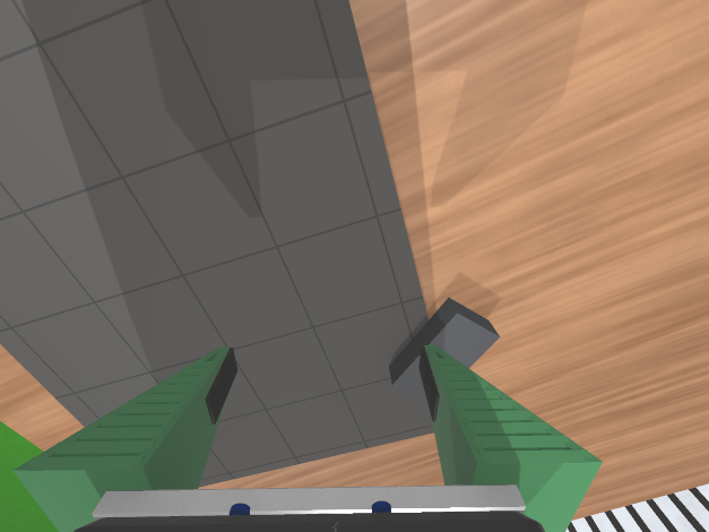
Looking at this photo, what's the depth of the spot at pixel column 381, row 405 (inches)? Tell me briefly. About 9.3 in.
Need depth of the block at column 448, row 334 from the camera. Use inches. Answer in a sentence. It's roughly 7.4 in from the lens.
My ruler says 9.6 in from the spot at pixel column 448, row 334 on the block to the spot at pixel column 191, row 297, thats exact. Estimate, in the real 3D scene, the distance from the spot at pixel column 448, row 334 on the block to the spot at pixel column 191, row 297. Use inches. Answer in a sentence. I get 9.6 in.
